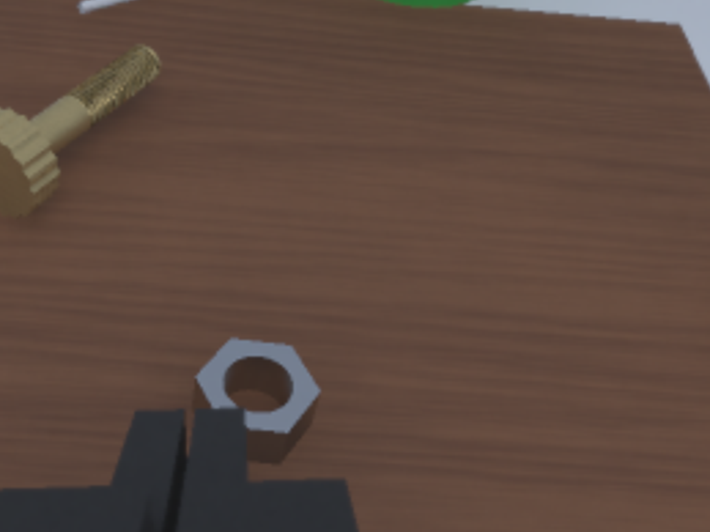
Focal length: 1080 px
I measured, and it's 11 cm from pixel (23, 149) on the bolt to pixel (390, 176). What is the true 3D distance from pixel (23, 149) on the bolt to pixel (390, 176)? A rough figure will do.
11 cm.

